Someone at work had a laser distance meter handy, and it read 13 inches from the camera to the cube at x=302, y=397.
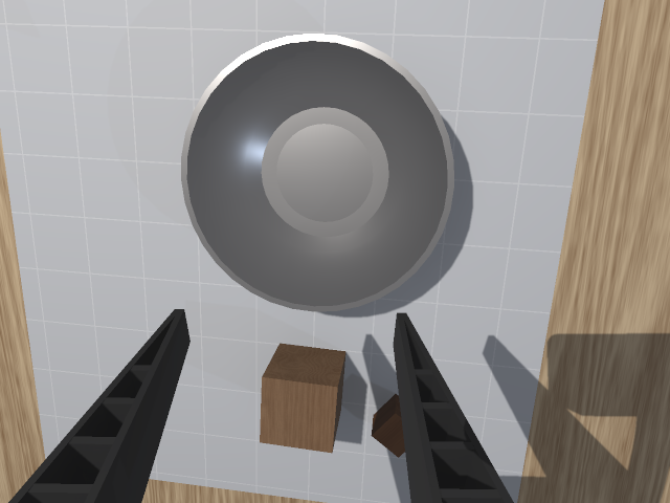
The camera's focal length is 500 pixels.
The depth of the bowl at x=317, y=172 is 13 inches.
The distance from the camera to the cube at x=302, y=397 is 13 inches.
